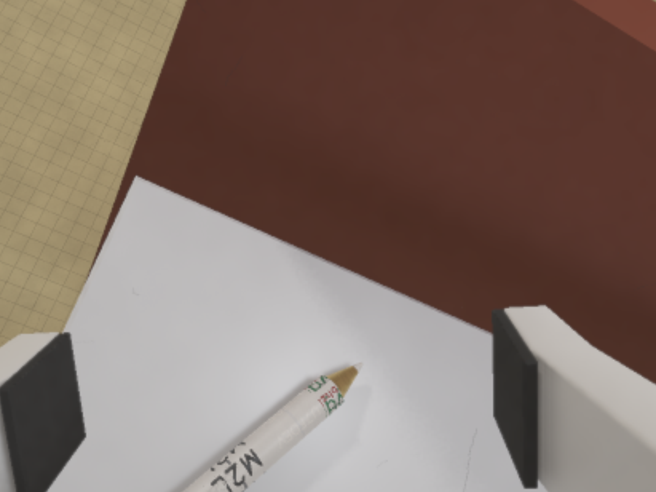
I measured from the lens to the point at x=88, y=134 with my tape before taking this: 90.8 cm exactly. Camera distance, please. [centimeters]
The depth is 90.8 cm.
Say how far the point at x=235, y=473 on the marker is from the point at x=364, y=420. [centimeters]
I get 6.9 cm.
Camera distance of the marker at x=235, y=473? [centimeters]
The camera is 27.7 cm from the marker at x=235, y=473.
